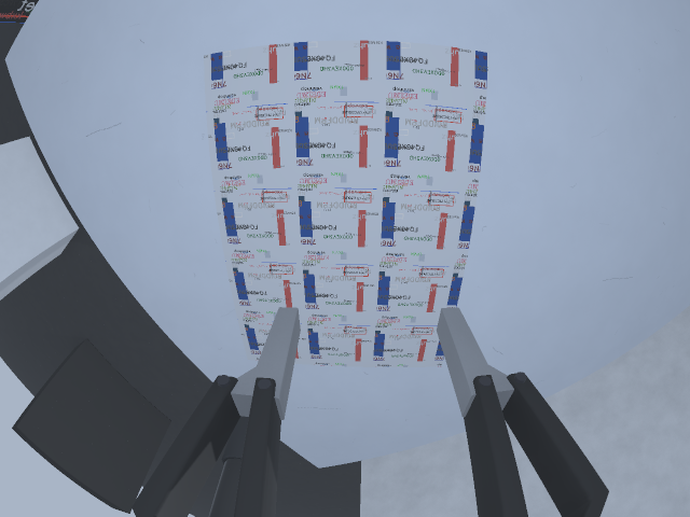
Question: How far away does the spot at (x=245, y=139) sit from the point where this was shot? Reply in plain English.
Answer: Around 217 mm.

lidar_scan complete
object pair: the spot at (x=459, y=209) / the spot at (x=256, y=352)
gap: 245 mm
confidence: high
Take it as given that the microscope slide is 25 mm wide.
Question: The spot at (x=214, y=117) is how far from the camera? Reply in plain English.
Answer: That's 210 mm.

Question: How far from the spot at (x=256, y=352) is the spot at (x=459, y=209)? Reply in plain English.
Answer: It comes to 245 mm.

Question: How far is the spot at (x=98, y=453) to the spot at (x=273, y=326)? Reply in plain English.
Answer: It comes to 2071 mm.

